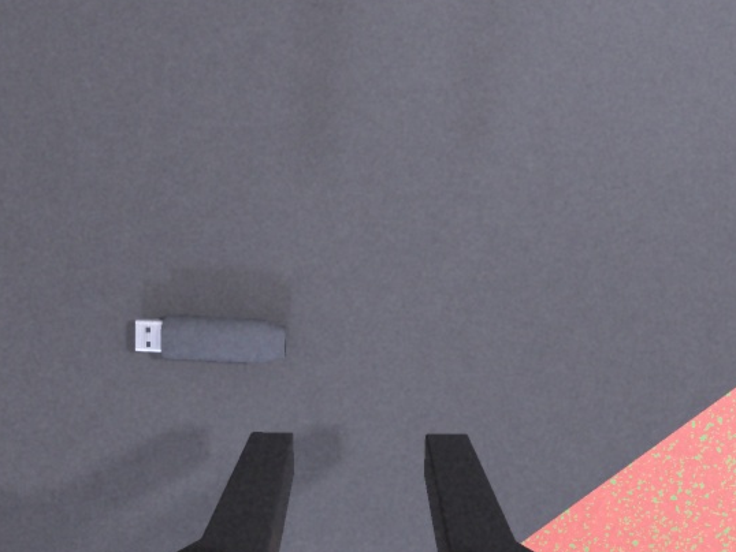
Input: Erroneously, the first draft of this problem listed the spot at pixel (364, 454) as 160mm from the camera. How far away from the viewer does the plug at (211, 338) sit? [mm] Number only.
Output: 148
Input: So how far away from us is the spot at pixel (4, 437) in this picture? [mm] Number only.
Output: 159
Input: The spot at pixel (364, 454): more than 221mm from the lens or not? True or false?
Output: False.
